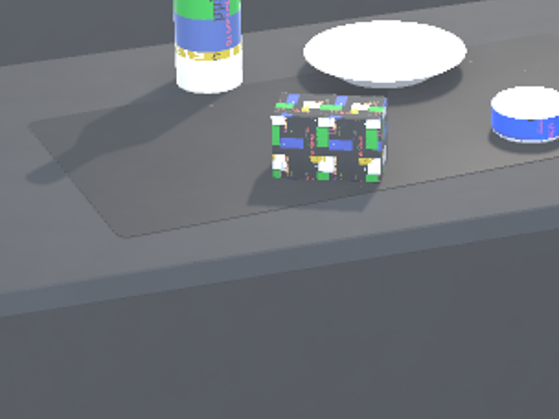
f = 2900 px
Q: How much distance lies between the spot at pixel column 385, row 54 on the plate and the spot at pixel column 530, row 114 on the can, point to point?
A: About 0.3 m.
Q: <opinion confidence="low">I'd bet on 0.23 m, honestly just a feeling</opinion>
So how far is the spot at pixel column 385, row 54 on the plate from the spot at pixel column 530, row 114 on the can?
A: About 0.3 m.
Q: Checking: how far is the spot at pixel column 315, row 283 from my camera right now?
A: About 3.82 m.
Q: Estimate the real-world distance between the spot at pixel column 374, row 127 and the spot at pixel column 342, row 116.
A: About 0.04 m.
